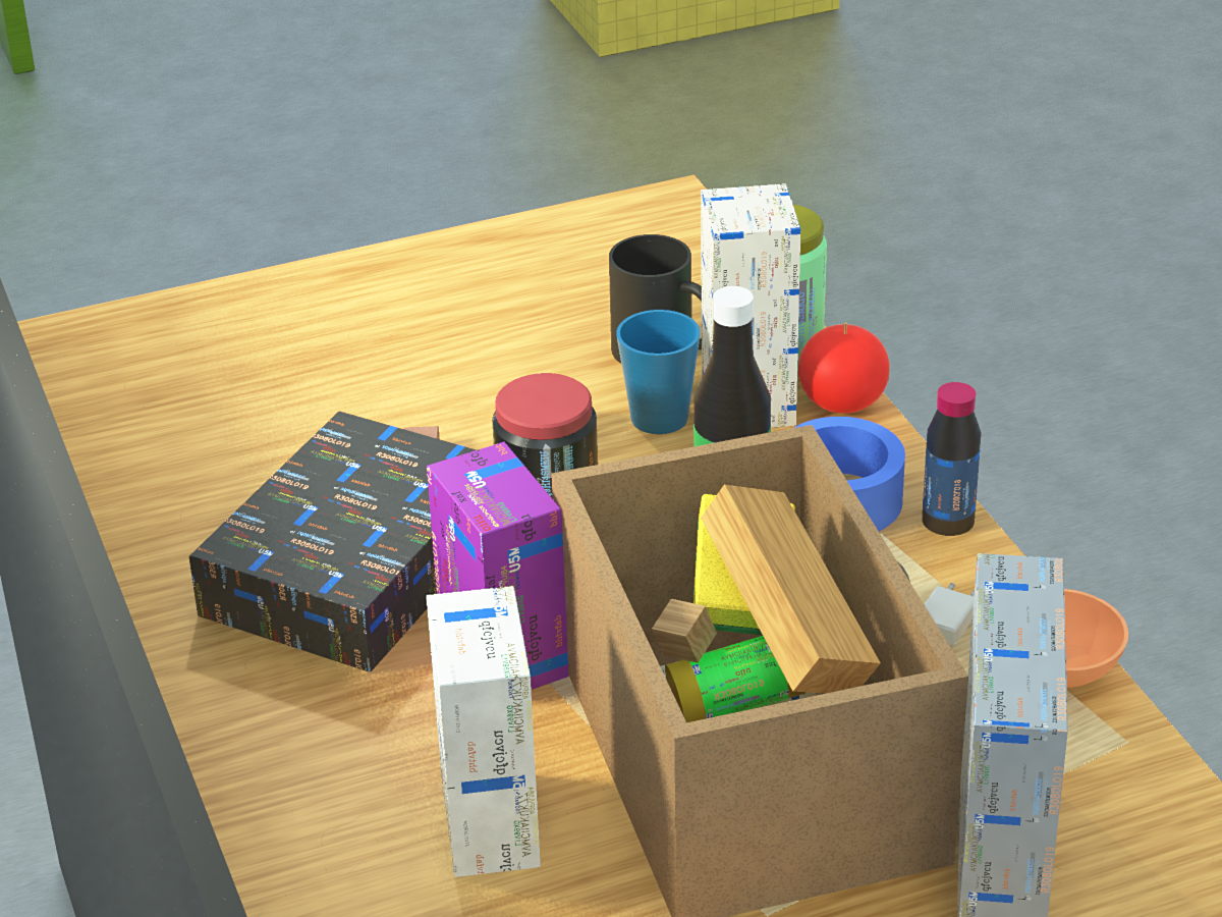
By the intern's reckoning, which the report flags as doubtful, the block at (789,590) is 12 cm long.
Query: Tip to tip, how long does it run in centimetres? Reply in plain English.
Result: The longest visible dimension of the block at (789,590) is 17cm.
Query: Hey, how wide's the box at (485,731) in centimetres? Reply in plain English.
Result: Measured across, the box at (485,731) comes to 6cm.
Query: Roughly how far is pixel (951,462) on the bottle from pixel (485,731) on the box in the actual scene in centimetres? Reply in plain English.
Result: Straight-line distance, pixel (951,462) on the bottle to pixel (485,731) on the box: 51cm.
